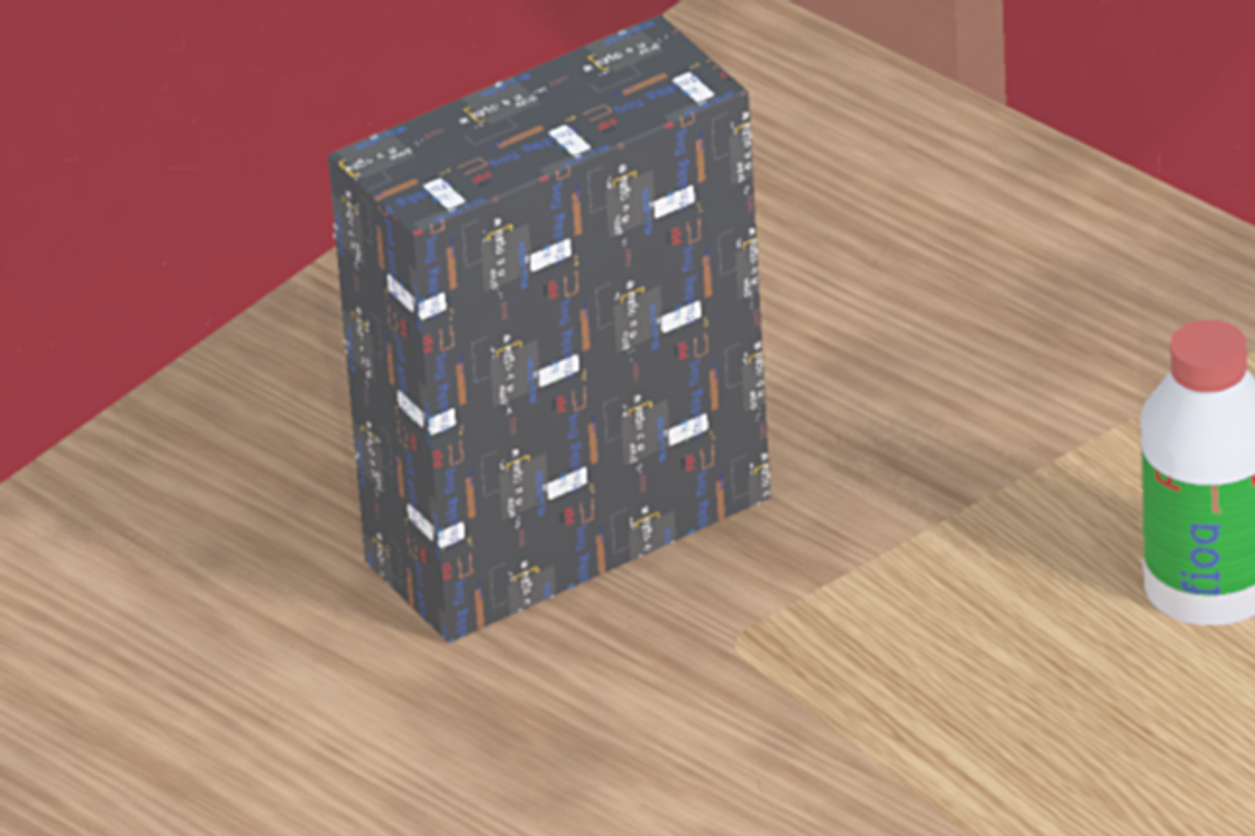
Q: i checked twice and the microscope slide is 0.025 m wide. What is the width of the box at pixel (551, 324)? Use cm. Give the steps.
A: Distance ≈ 365.2 cm
Edge pixels: (345, 348), (758, 310)
Size in the image = √((758 − 345)² + (348 − 310)²) = 415 px
Focal length ≈ 9260 px
Actual size = distance × size in the image ÷ focal length = 365.2 × 415 ÷ 9260 = 16.4 cm
